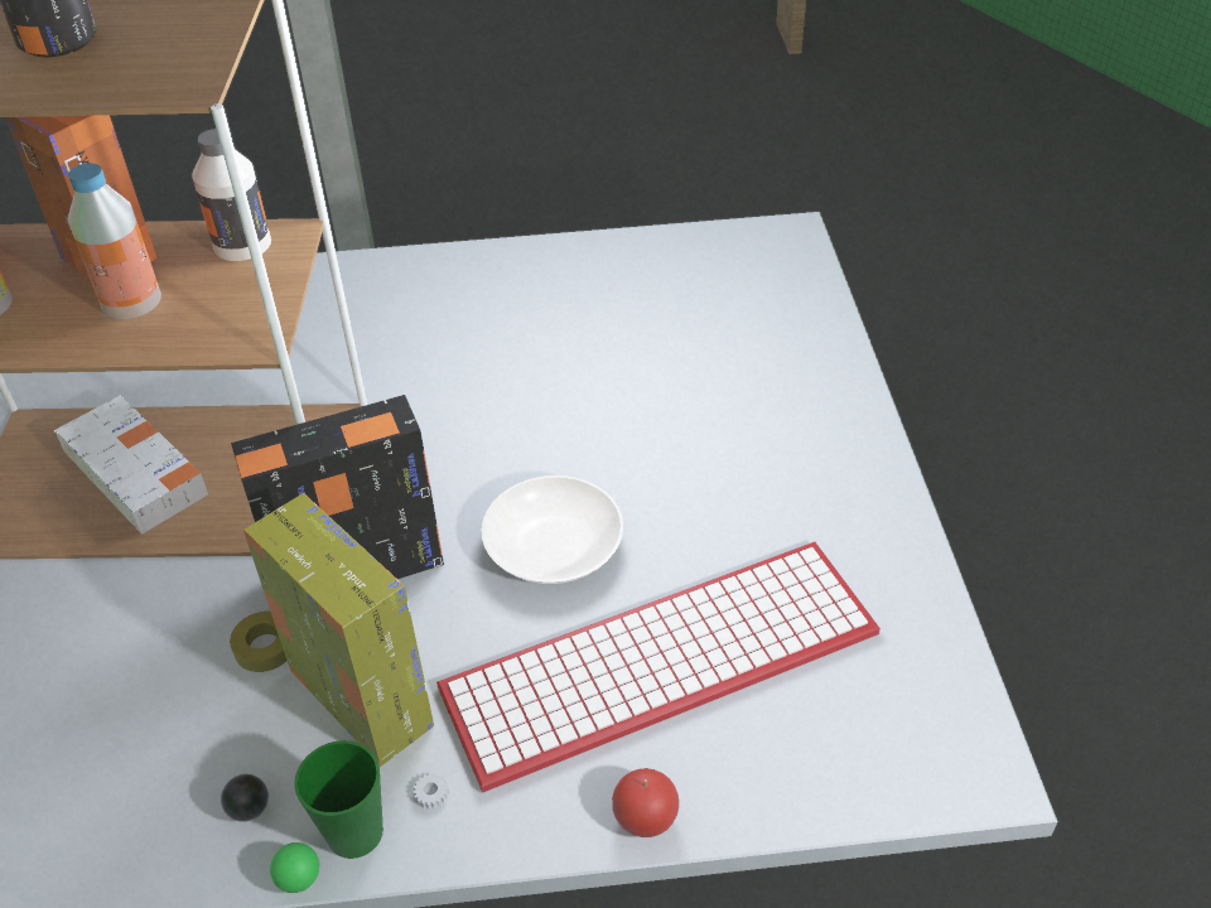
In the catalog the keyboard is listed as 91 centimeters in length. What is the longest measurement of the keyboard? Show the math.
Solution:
Real span ≈ 91.0 cm, as given
There's nothing to calculate: the length is 91.0 cm.
